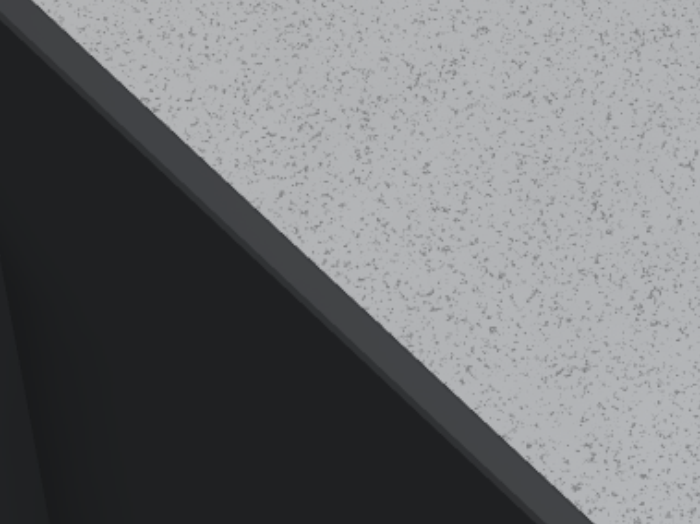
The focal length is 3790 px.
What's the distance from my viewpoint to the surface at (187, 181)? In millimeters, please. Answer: 755 mm
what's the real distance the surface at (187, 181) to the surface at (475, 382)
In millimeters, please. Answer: 432 mm
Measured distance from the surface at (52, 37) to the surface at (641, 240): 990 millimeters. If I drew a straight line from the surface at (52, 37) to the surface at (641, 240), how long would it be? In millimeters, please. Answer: 990 mm
